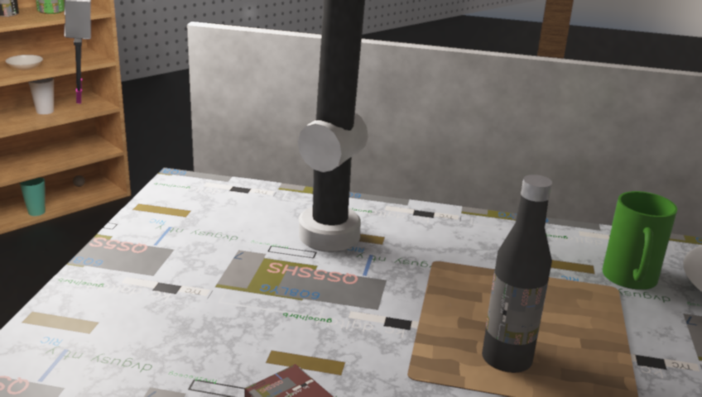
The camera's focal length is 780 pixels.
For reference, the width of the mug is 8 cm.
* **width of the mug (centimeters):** 8
